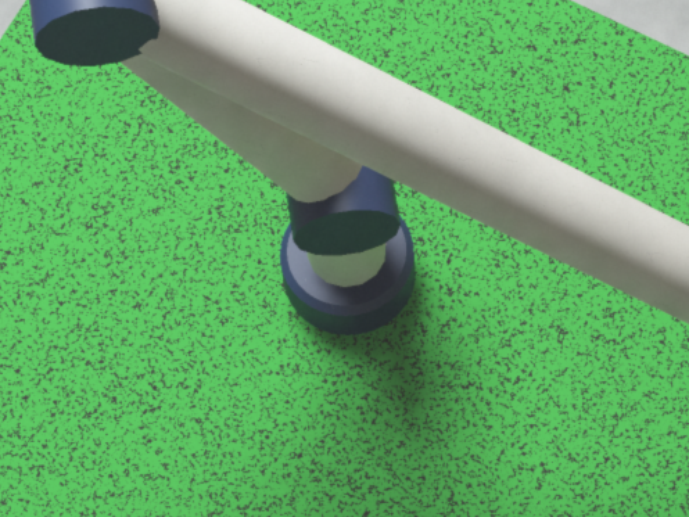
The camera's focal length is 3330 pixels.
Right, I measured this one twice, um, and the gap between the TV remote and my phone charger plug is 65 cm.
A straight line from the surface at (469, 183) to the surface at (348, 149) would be 6 cm long.
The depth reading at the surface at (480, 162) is 150 cm.
